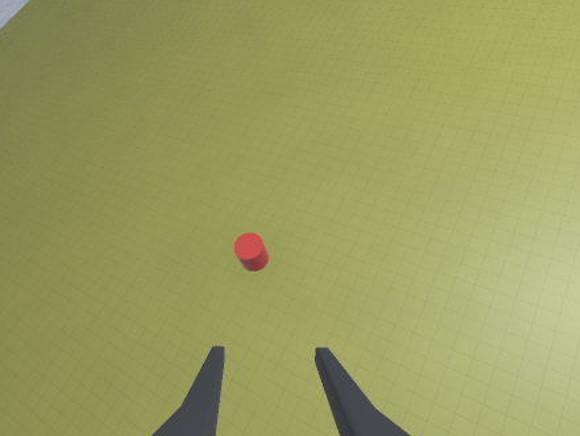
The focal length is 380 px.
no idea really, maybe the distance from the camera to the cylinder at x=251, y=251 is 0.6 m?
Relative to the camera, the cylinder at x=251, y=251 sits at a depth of 0.286 m.
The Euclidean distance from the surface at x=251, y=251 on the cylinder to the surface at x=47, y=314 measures 0.195 m.
